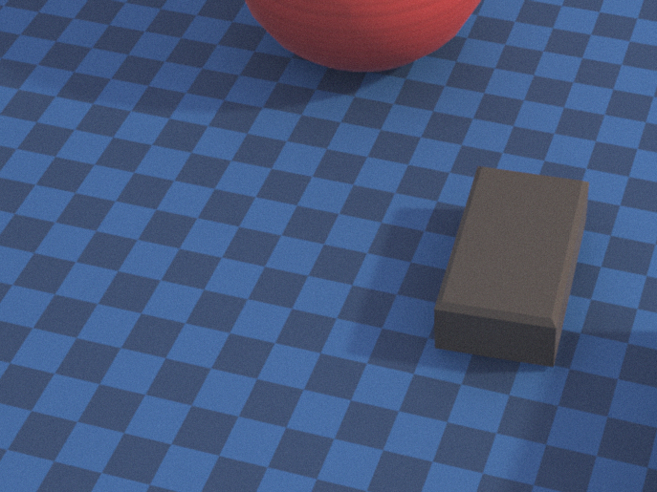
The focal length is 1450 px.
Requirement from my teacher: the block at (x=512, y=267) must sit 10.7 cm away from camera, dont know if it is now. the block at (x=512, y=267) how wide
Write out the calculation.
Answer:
Depth ≈ 31.4 cm
Endpoints: (451, 251), (572, 278)
Size in the image = sqrt((572 - 451)^2 + (278 - 251)^2) = 124 px
Physical size = depth * size in the image / focal length = 31.4 * 124 / 1450 = 2.7 cm
